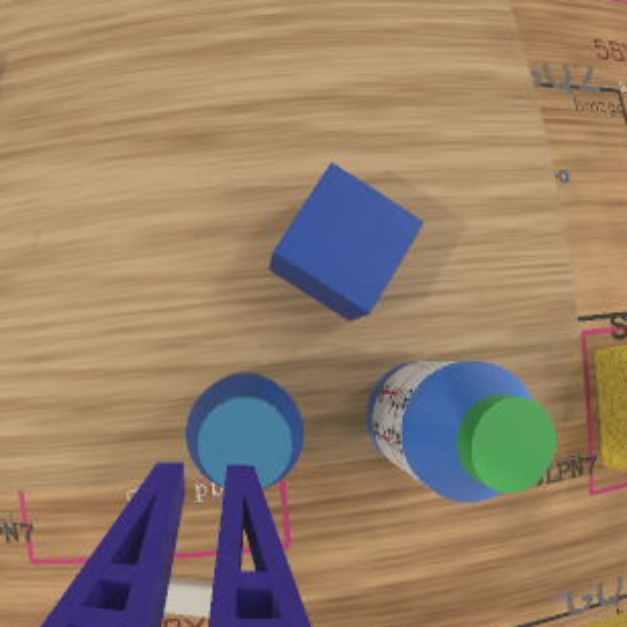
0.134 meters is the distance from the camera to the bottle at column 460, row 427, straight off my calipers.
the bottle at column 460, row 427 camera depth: 0.134 meters
